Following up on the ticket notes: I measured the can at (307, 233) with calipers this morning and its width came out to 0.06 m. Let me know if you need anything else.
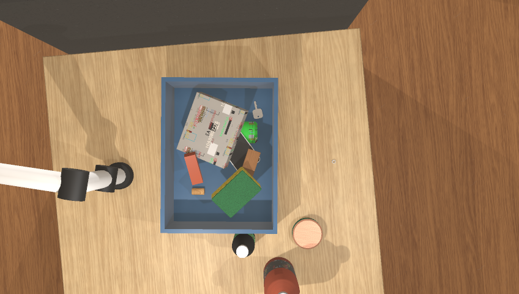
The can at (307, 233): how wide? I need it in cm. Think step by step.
Physical span = 6.0 cm (as stated)
There's nothing to calculate: the width is 6.0 cm.
